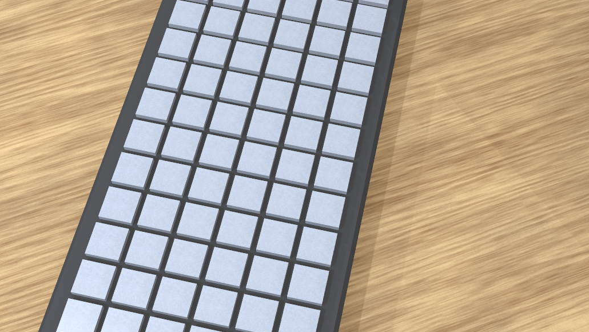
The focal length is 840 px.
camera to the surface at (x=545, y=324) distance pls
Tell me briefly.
Relative to the camera, the surface at (x=545, y=324) sits at a depth of 387mm.
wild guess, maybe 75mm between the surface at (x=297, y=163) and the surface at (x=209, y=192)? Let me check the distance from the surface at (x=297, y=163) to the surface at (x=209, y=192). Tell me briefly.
A string stretched from the surface at (x=297, y=163) to the surface at (x=209, y=192) would measure 45mm.
